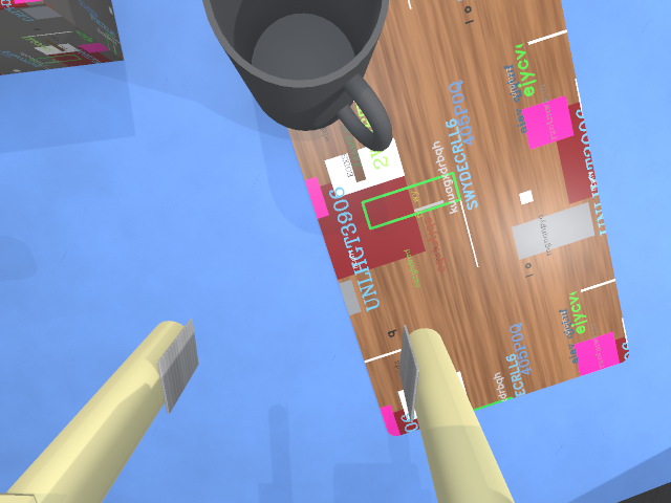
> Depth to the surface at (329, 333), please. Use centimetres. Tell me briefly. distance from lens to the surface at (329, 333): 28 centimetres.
That's given as 28 centimetres.
